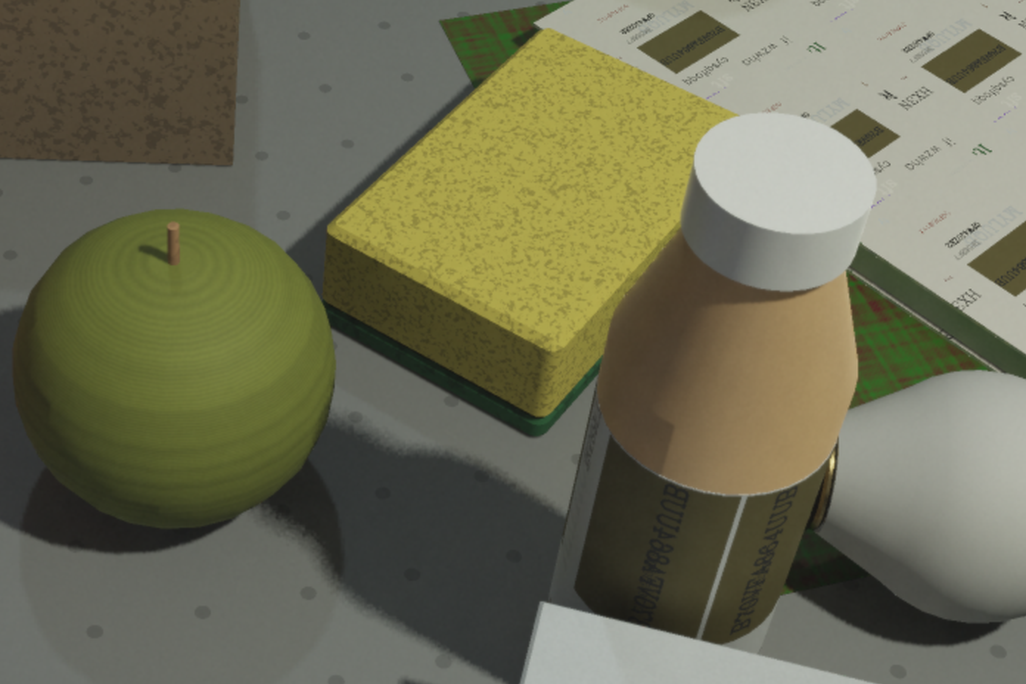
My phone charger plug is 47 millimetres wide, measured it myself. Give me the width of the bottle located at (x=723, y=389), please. 44 millimetres.
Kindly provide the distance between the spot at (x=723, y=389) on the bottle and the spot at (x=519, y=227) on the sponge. 142 millimetres.
